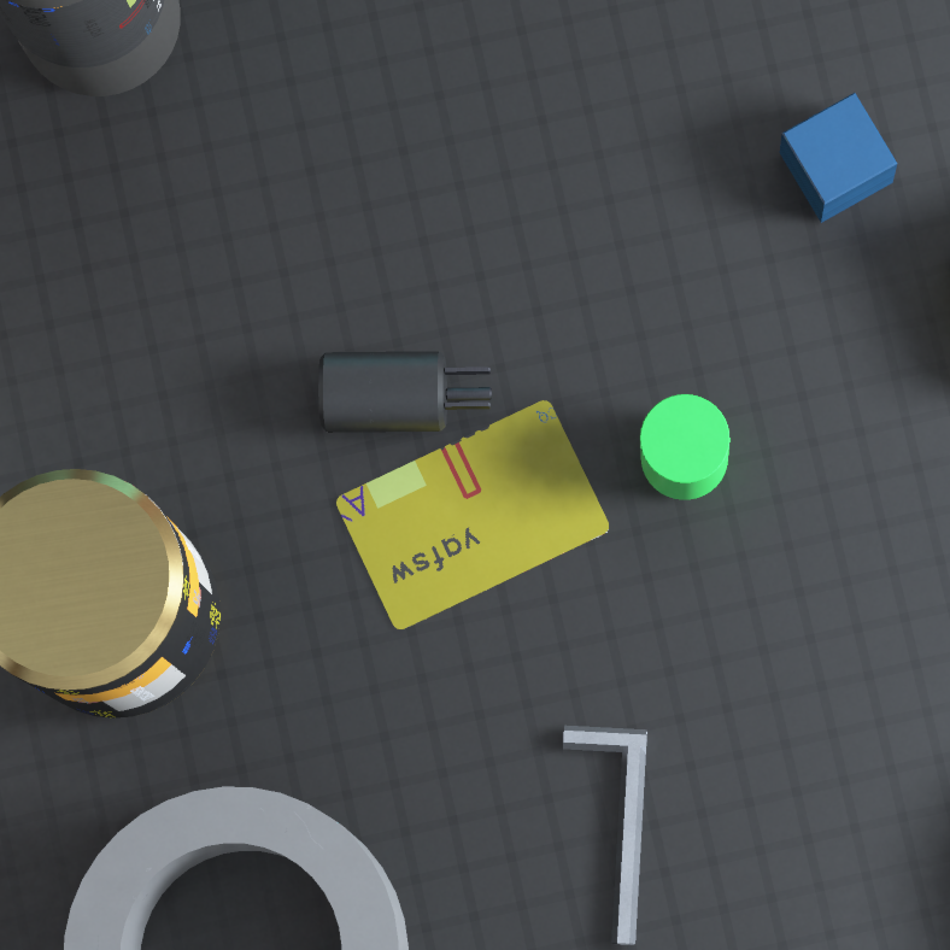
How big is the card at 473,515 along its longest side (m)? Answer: Roughly 0.09 metres at its longest.
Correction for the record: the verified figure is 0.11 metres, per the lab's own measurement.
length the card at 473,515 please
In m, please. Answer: 0.11 metres.
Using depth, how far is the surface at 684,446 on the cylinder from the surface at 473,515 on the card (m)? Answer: 0.11 metres
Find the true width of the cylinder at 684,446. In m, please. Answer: 0.04 metres
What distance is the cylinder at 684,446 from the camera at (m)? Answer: Depth: 1.67 metres.
